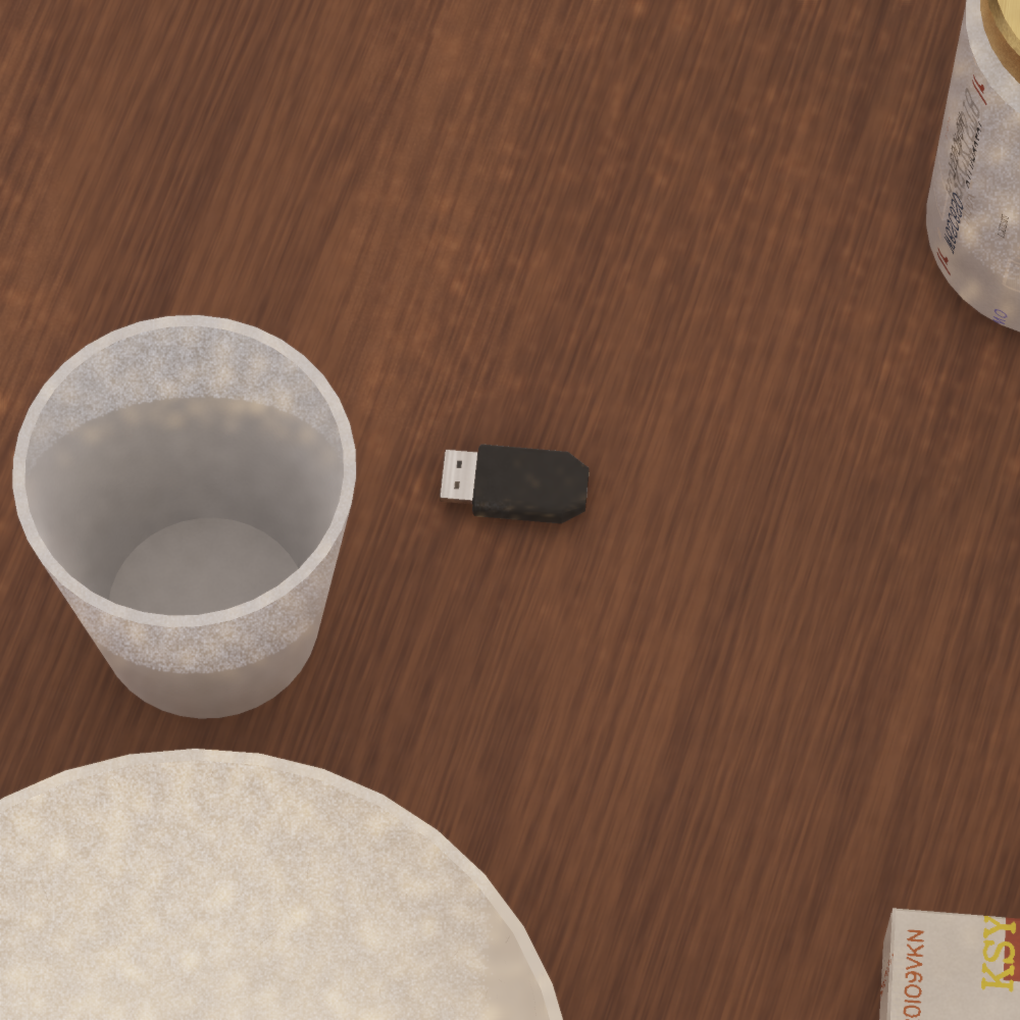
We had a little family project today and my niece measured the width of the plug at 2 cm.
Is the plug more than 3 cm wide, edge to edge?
No.
